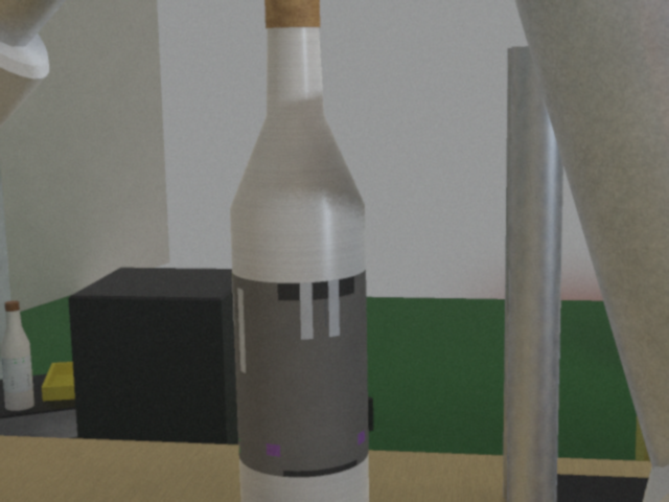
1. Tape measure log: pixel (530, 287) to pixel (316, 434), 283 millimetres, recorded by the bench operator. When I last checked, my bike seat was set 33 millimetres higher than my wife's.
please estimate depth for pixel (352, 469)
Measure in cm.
81.2
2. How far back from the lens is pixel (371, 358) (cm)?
561.5
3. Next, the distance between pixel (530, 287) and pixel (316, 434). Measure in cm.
28.3
